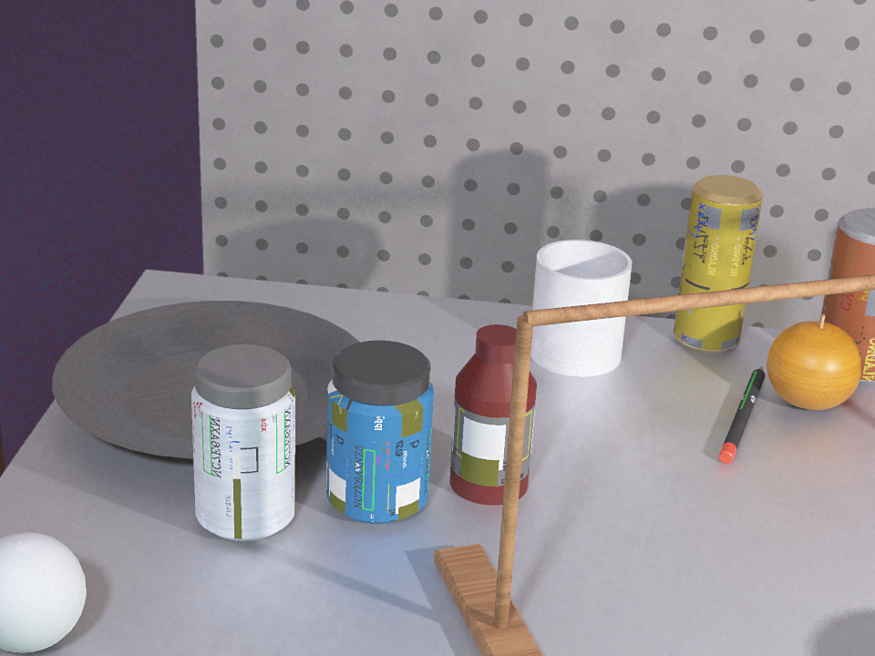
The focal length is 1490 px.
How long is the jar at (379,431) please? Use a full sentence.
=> The overall length of the jar at (379,431) works out to 11.7cm.
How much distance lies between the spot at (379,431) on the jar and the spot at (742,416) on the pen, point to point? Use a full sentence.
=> Taking depth into account, the spot at (379,431) on the jar and the spot at (742,416) on the pen are 30.4cm apart.
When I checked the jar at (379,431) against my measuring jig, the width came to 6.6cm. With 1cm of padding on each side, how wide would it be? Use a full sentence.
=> That comes to 8.6cm.
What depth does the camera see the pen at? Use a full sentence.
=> The camera is separated from the pen by 108.6cm.
